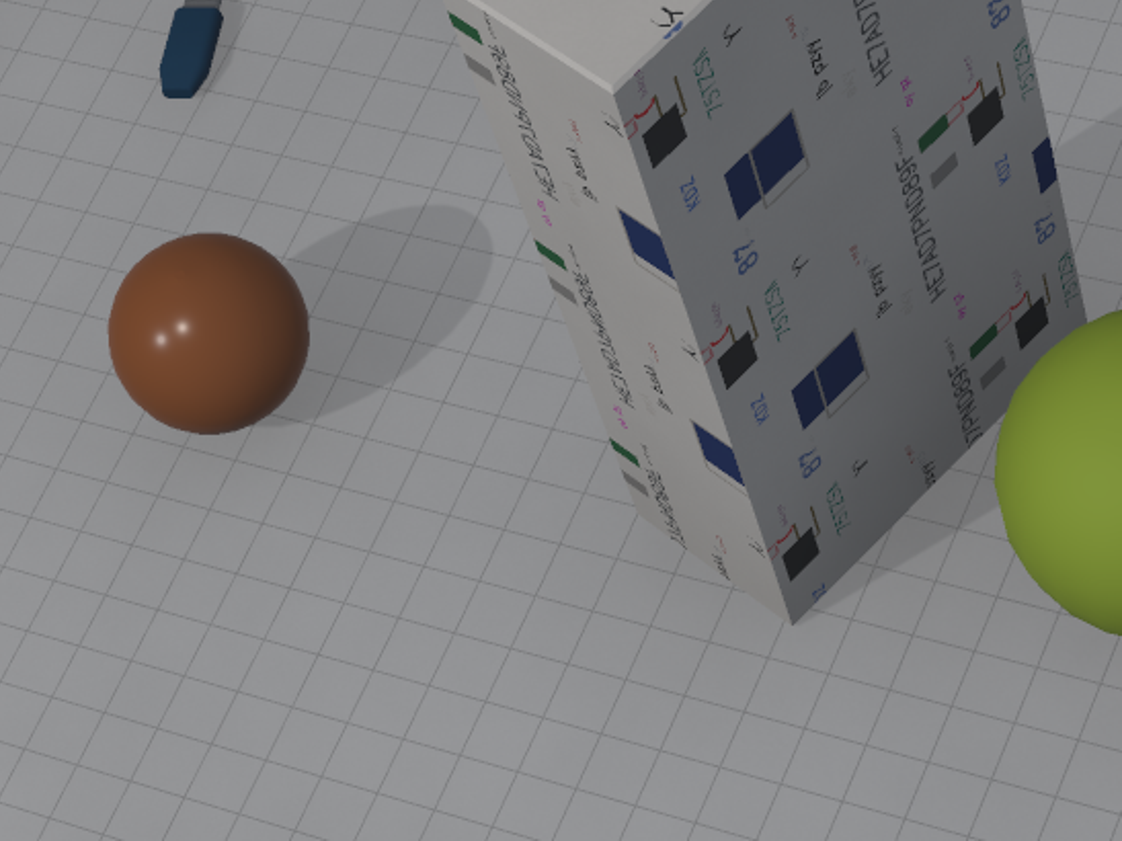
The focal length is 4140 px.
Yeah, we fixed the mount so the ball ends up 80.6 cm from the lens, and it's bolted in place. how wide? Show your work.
Depth ~ 80.6 cm (given)
Endpoints: (109, 333), (308, 333)
Apparent size = 308 - 109 = 199 px
True size = depth * apparent size / focal length = 80.6 * 199 / 4140 = 3.9 cm
